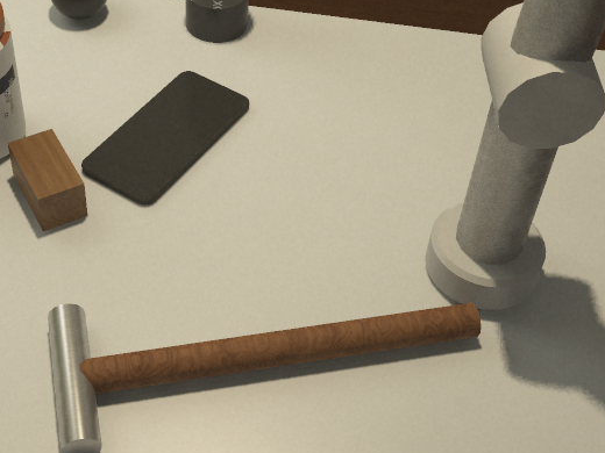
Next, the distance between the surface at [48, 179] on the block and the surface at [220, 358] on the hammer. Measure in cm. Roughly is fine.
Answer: 21 centimetres
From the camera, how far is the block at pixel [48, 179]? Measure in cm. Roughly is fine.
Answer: 83 centimetres
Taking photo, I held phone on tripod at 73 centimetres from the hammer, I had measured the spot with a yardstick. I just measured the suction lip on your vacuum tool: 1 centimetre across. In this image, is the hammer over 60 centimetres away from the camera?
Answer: yes
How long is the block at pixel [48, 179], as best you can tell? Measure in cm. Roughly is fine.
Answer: 8 centimetres
